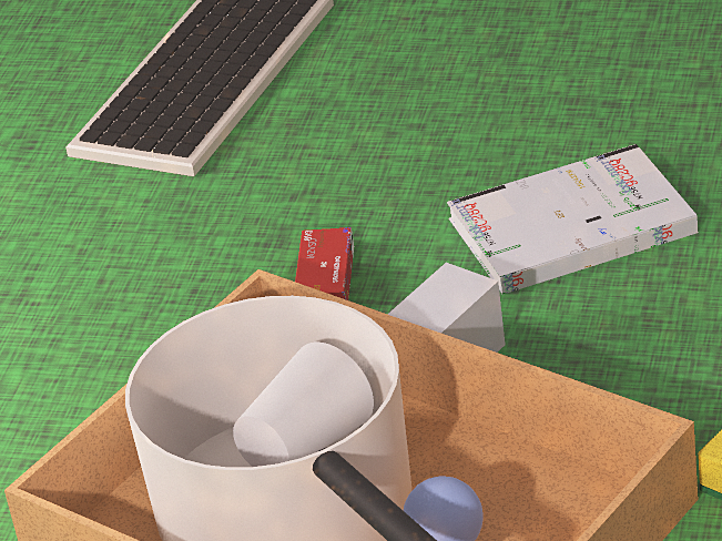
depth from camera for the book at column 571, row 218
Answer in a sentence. I'd say 2.15 m.
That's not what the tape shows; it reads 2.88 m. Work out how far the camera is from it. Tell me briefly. 2.88 m, as you mentioned.
